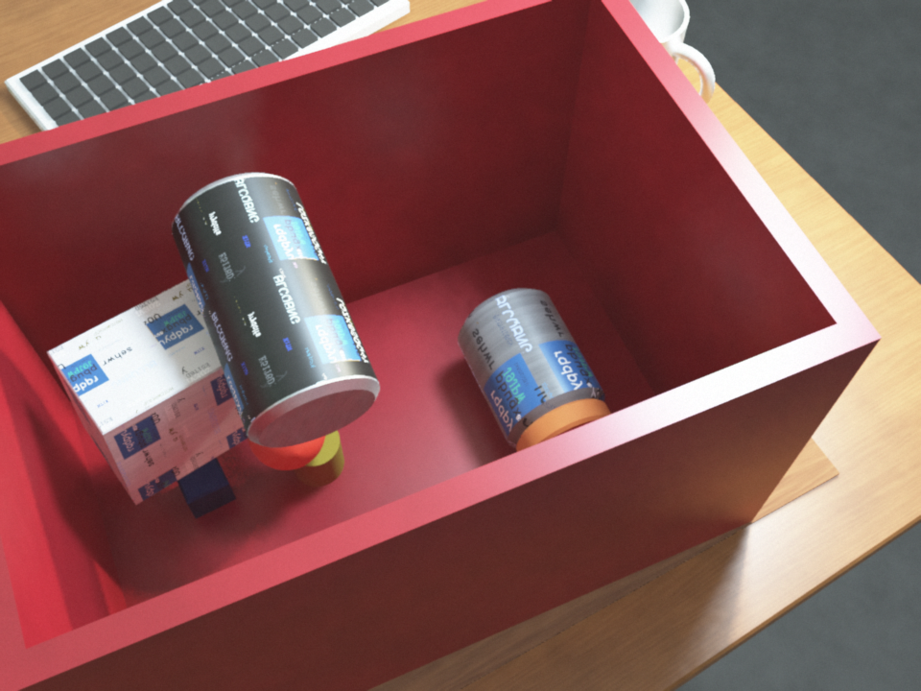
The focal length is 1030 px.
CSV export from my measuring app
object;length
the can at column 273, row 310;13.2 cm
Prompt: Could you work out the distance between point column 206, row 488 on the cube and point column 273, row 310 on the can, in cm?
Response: 18.6 cm

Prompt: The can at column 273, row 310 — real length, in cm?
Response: 13.2 cm

